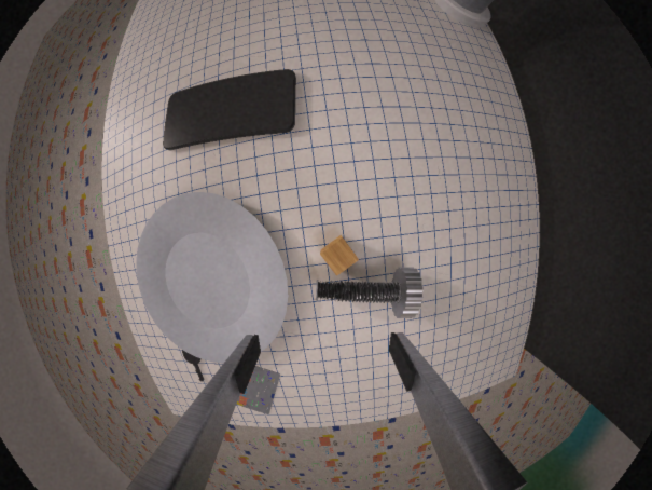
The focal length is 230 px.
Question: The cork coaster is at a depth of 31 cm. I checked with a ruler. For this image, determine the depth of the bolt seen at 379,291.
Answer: 19.6 cm from the camera.

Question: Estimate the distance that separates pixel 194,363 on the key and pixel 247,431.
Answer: The distance is about 150.4 cm.

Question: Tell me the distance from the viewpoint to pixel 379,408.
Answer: 25.5 cm, roughly.

